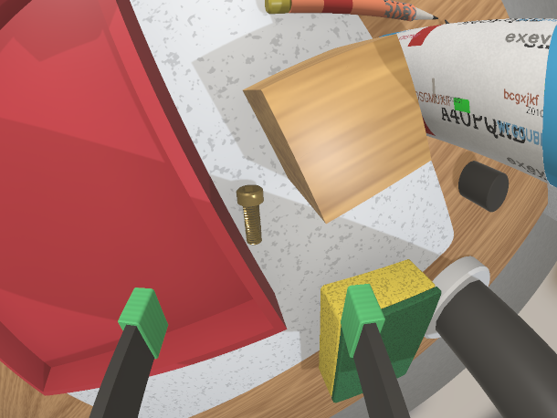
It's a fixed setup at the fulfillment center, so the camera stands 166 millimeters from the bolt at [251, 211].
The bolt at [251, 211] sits 166 millimeters from the camera.
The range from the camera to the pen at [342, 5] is 124 millimeters.
